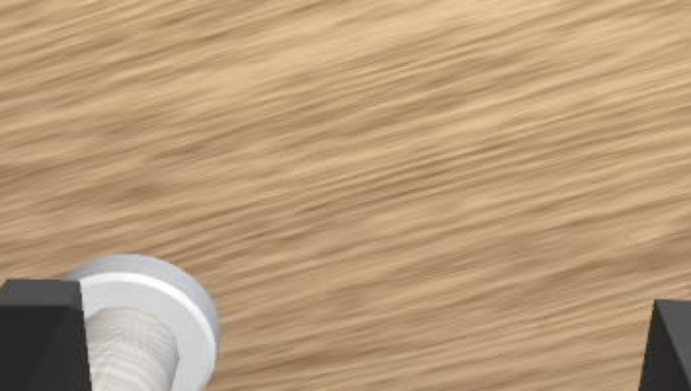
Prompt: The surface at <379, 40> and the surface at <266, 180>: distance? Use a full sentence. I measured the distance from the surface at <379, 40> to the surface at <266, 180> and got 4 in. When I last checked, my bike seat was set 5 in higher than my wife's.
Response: The distance from the surface at <379, 40> to the surface at <266, 180> is 4 in.

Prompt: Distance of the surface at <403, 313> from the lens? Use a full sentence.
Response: Measured from the camera, the surface at <403, 313> is 23 in away.

